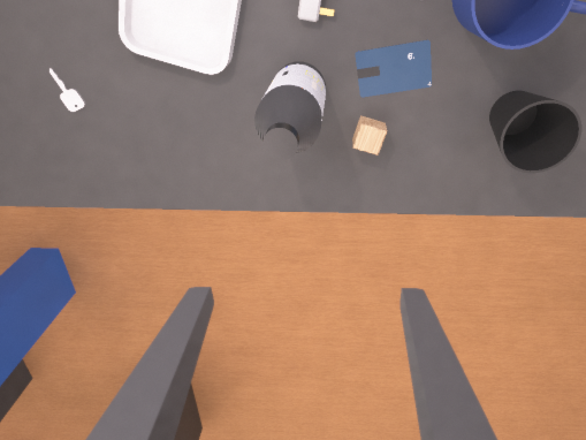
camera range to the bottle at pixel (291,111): 14.6 in
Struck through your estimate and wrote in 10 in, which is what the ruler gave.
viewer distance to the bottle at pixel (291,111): 10 in
